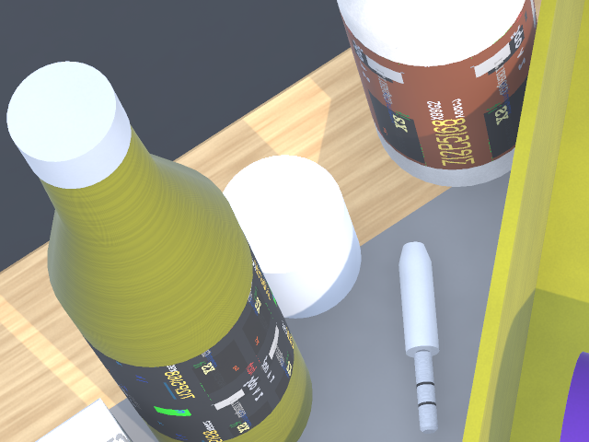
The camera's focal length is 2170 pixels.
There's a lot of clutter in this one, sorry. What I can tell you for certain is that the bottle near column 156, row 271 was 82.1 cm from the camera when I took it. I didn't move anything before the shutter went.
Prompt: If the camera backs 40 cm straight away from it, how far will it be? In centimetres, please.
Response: It works out to 122.1 cm.

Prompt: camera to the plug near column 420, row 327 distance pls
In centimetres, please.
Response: In camera coordinates, the plug near column 420, row 327 has a depth of 100.4 cm.

